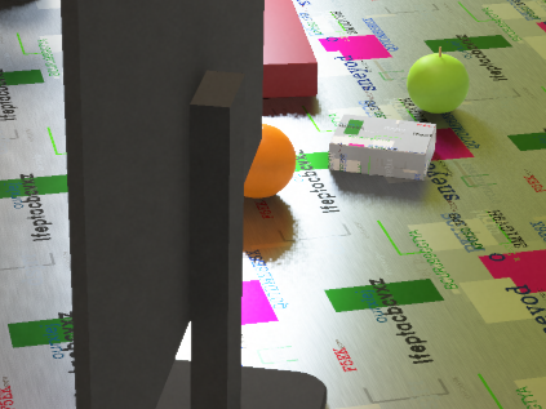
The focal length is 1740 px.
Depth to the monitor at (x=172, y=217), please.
41.1 inches.
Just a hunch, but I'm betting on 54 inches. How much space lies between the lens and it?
41.1 inches.
